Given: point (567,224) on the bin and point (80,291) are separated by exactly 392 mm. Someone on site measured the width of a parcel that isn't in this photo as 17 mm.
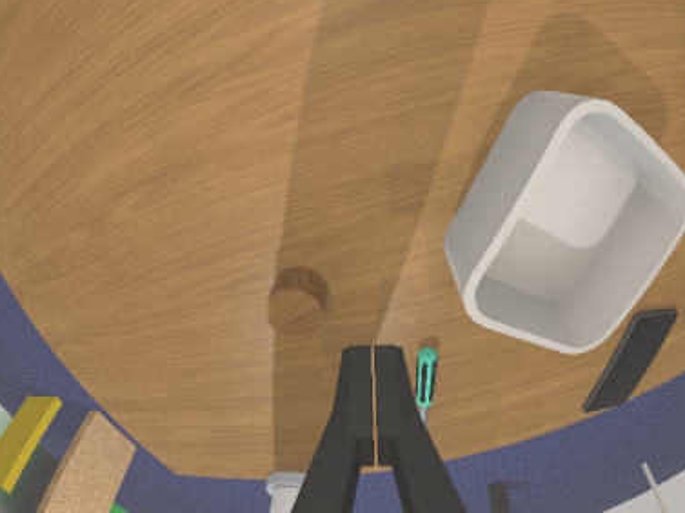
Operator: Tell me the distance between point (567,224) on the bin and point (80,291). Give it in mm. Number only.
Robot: 392
